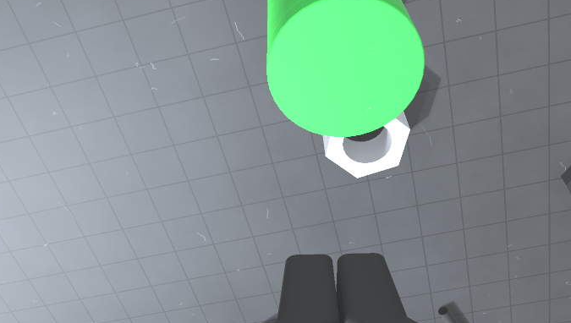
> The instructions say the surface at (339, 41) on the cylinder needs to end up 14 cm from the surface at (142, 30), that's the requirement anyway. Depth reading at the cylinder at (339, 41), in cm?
22
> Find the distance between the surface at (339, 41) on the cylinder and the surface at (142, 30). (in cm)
12
